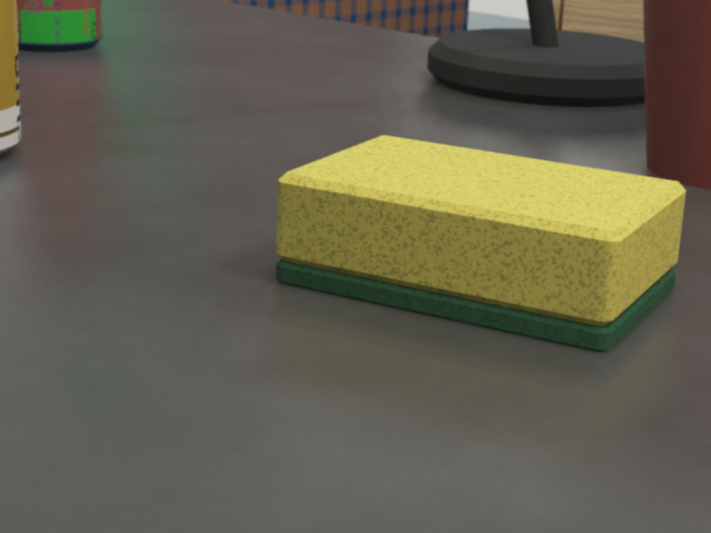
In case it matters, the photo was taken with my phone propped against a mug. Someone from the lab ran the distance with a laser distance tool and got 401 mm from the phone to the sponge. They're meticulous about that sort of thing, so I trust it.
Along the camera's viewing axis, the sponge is 401 mm out.
